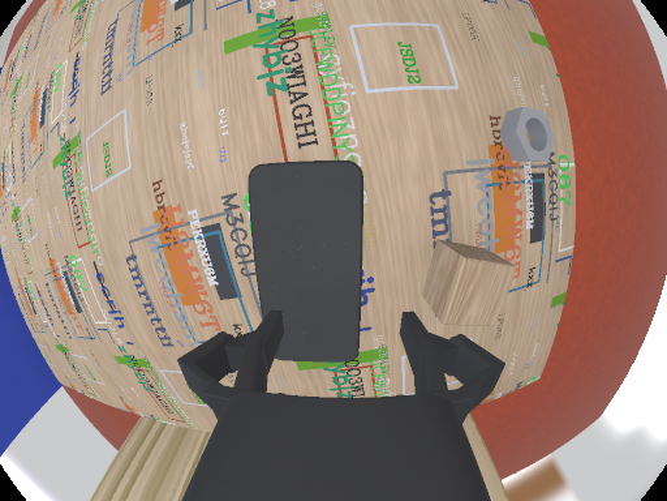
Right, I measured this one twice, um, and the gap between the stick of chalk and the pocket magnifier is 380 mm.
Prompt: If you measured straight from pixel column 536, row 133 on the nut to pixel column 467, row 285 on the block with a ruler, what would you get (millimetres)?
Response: approx 135 mm

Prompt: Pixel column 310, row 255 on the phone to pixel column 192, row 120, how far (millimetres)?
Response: Estimated: 131 mm.

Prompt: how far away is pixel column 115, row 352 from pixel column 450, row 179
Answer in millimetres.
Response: That's roughly 406 mm.

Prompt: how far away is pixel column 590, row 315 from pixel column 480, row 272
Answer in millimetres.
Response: Around 2181 mm.

